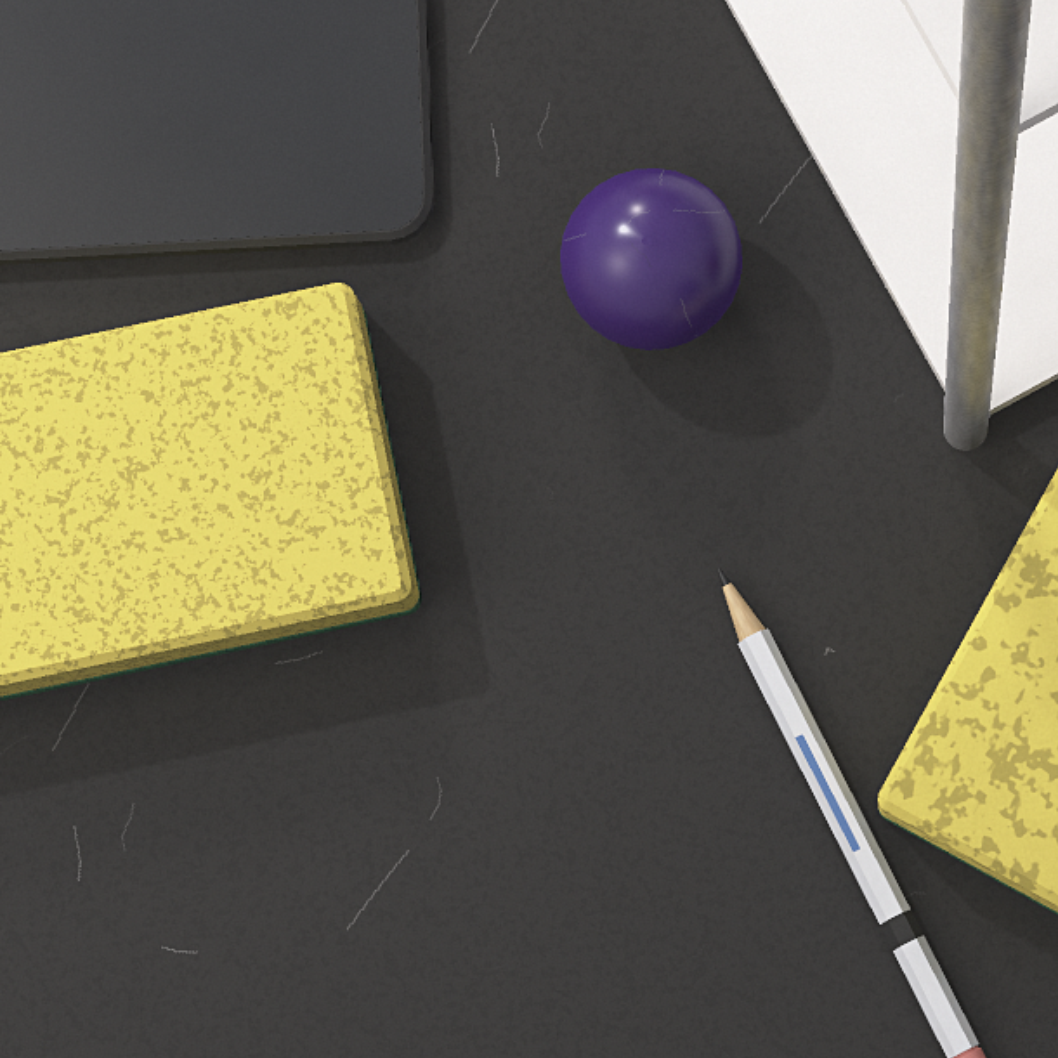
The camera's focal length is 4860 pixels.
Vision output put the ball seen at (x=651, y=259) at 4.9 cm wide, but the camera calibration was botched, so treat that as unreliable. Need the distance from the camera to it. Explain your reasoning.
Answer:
Actual size: about 3.9 cm
Edges: (561, 259), (741, 259)
Size in the image = 741 - 561 = 180 px
Depth = focal length * actual size / size in the image = 4860 * 3.9 / 180 = 105.3 cm
